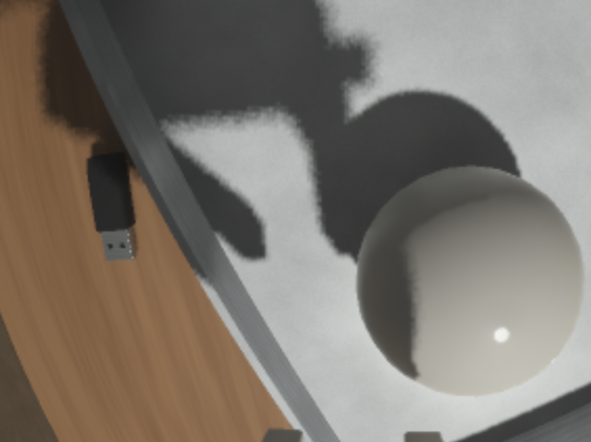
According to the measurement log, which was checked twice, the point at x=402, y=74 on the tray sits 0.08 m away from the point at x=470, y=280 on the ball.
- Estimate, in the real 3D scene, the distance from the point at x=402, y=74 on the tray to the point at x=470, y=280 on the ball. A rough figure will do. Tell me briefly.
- It's 0.08 m, as stated.
